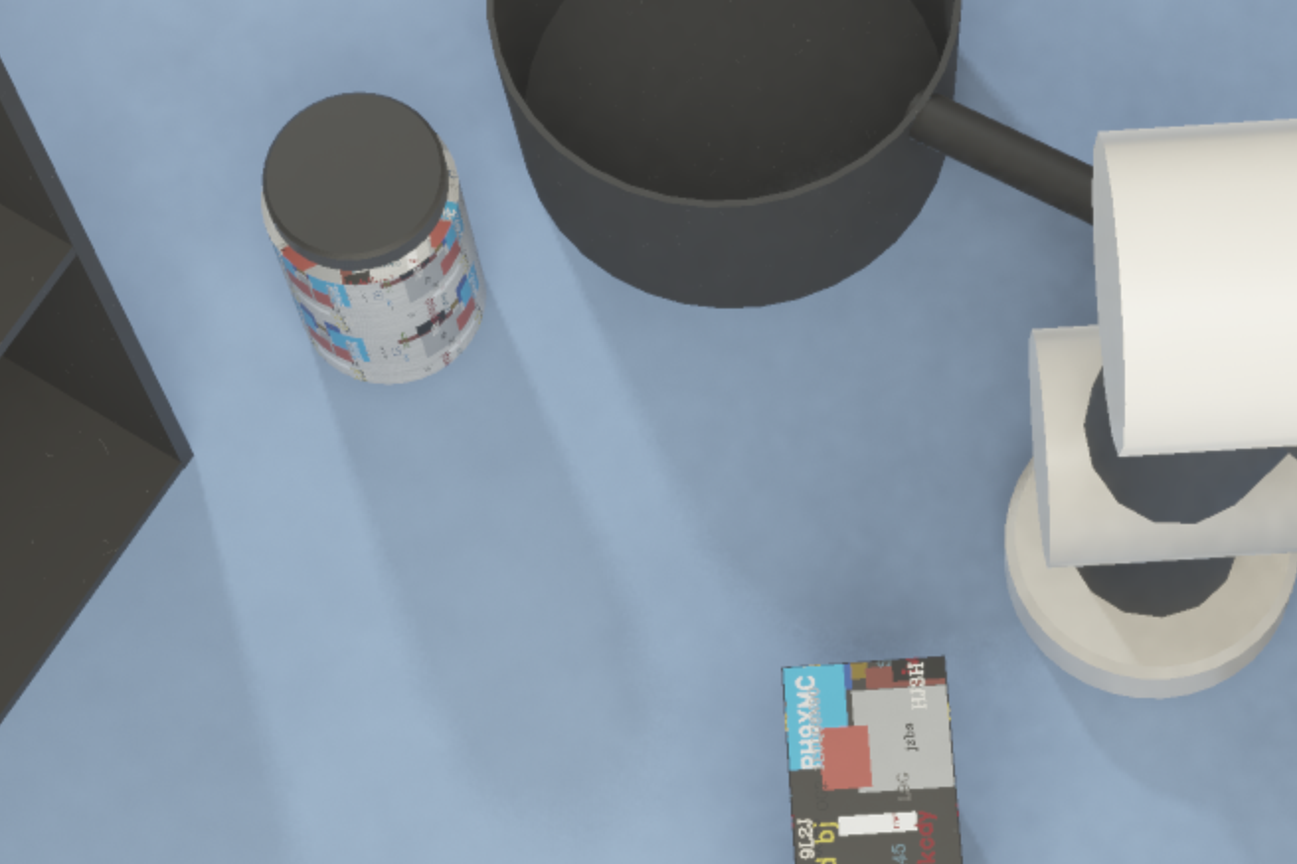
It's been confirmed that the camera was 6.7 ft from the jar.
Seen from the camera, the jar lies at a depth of 6.7 ft.
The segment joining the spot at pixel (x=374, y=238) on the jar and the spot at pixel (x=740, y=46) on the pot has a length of 1 ft.
